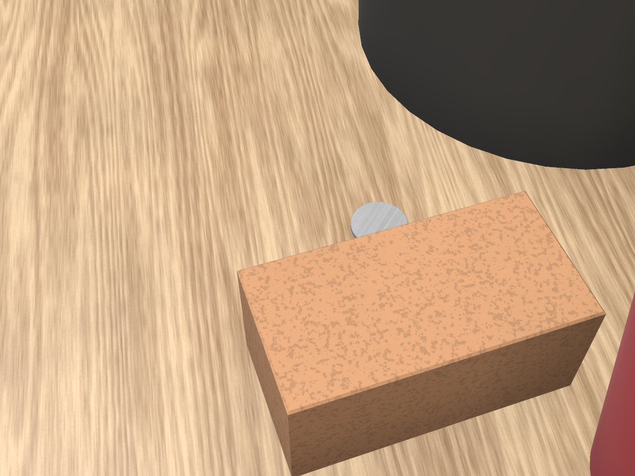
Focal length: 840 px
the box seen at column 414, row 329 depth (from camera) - 10.1 inches
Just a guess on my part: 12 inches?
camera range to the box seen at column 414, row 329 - 10.1 inches
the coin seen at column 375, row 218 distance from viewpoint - 13.5 inches
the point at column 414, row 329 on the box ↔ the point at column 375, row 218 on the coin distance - 3.7 inches
